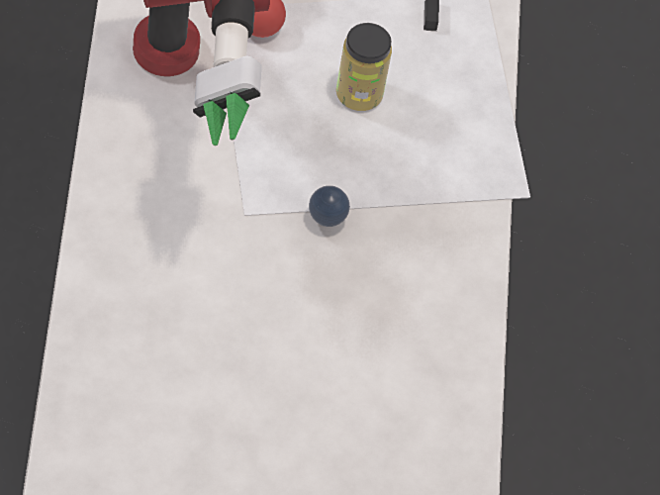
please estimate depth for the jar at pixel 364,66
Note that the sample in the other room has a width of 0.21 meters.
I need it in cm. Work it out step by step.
Real size ≈ 6.5 cm
Edge pixels: (341, 62), (386, 71)
Size in pixels = √((386 - 341)² + (71 - 62)²) = 46 px
Focal length ≈ 2750 px
Distance from the camera = focal length · real size / size in pixels = 2750 · 6.5 / 46 = 388.6 cm
